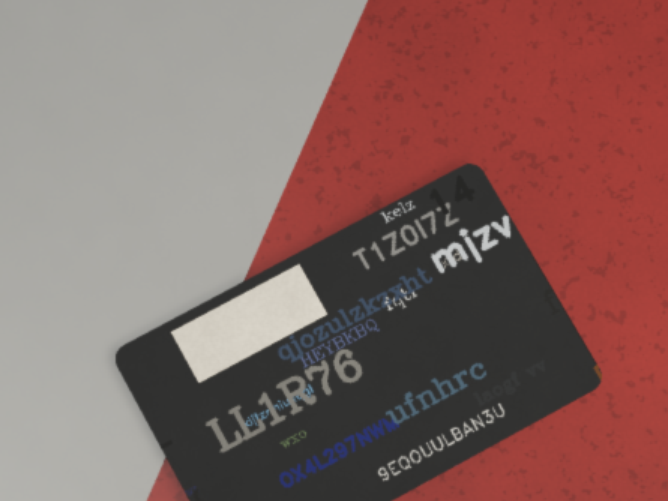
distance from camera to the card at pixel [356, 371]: 42.9 cm
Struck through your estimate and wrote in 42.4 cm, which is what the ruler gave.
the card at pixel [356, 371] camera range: 42.4 cm
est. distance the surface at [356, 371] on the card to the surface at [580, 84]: 7.7 cm
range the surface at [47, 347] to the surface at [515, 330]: 9.5 cm
